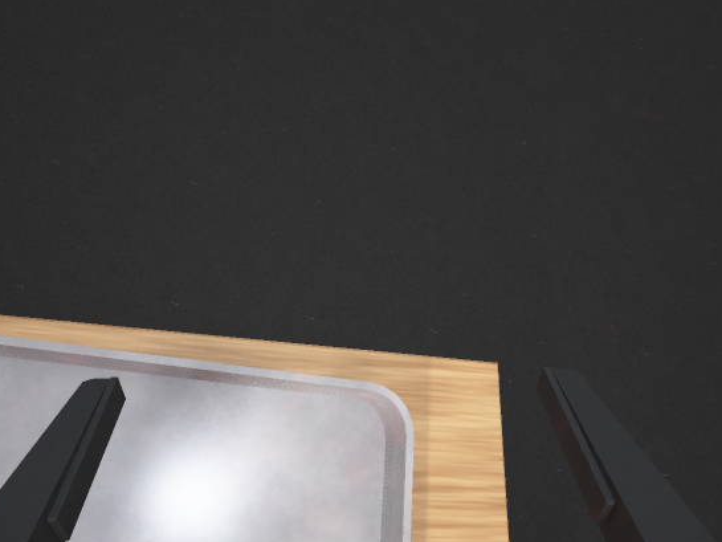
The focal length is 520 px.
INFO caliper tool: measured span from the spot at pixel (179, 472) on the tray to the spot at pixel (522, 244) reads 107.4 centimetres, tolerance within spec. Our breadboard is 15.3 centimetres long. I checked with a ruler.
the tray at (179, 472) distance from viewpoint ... 33.2 centimetres.
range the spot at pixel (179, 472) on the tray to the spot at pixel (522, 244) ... 107.4 centimetres.
